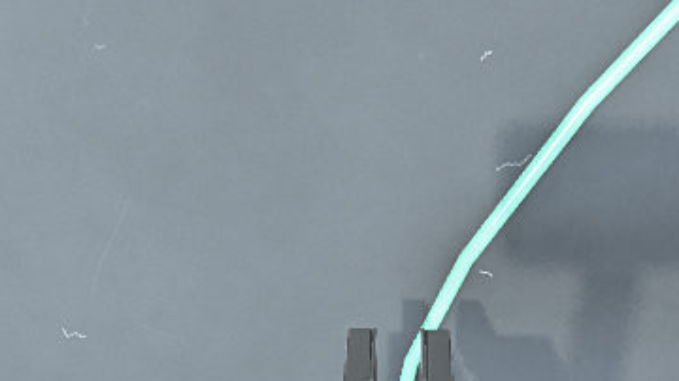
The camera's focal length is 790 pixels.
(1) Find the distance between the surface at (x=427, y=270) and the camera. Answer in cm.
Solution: roughly 20.8 cm
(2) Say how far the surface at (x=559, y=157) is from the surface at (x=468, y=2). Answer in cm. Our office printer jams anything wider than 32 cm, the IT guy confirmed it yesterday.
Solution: roughly 4.5 cm
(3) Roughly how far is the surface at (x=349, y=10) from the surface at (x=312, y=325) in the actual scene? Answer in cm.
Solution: roughly 8.9 cm
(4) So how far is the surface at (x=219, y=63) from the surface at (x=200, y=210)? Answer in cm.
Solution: roughly 4.1 cm
